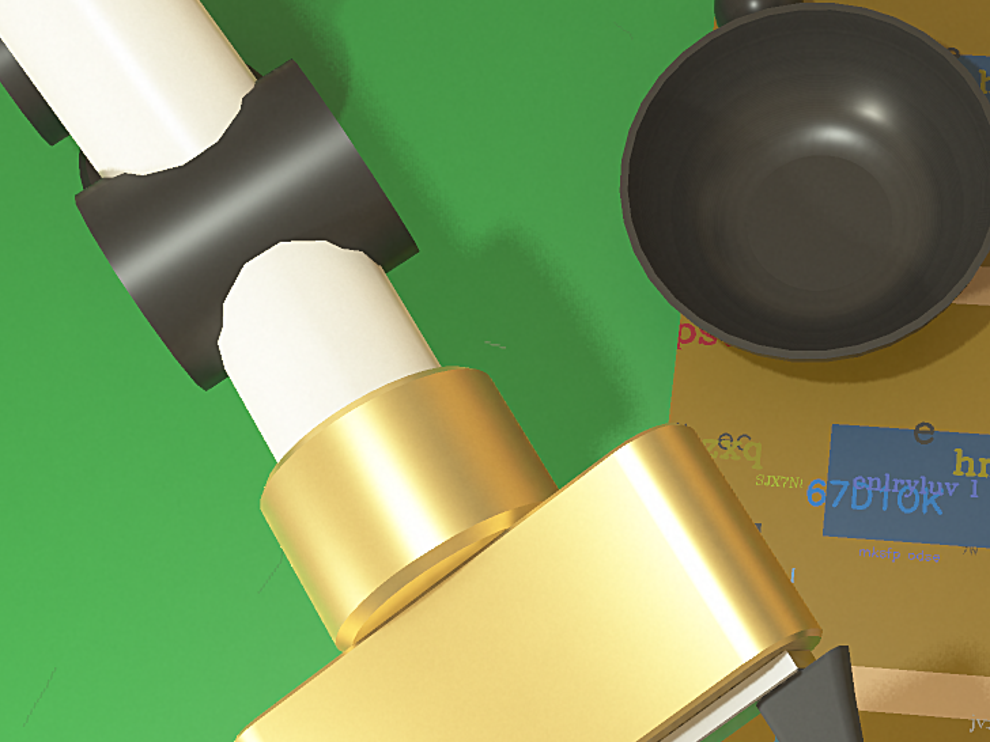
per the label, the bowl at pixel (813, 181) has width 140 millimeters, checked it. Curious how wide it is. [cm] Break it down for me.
Actual size = 14.0 cm (given)
So the width is 14.0 cm.
